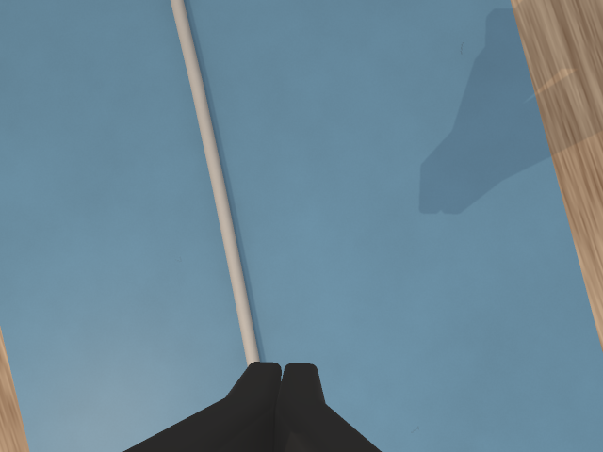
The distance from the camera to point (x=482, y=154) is 26 cm.
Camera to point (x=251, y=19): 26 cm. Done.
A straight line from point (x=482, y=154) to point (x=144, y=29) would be 19 cm long.
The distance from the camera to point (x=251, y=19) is 26 cm.
